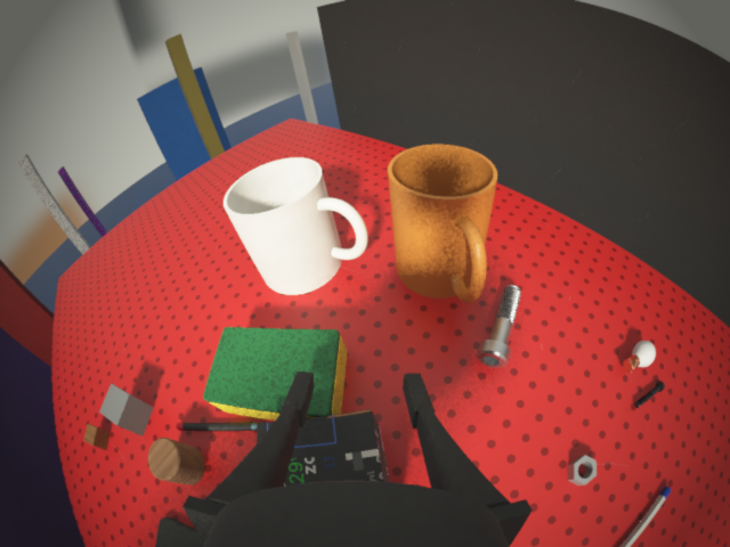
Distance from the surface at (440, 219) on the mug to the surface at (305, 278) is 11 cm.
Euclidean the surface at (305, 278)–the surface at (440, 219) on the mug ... 11 cm
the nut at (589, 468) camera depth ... 11 cm
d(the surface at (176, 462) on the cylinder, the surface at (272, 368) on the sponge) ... 8 cm
